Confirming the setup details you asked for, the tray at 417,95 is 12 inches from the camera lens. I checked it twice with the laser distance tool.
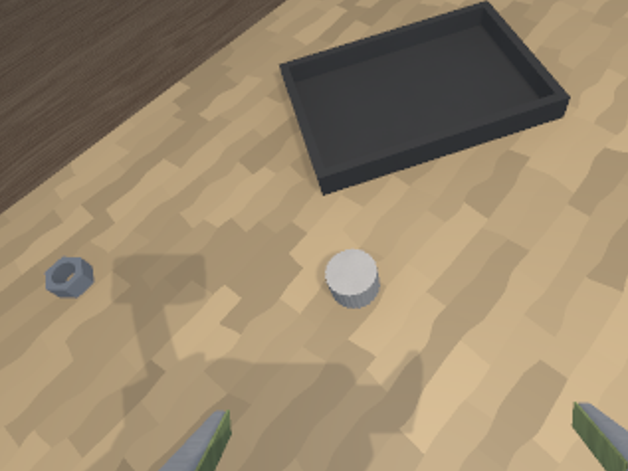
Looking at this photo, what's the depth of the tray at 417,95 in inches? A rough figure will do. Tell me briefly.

That's given as 12 inches.

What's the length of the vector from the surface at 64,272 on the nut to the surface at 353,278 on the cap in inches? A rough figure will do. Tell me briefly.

7 inches

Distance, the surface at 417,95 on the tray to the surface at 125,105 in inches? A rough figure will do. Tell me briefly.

I get 45 inches.

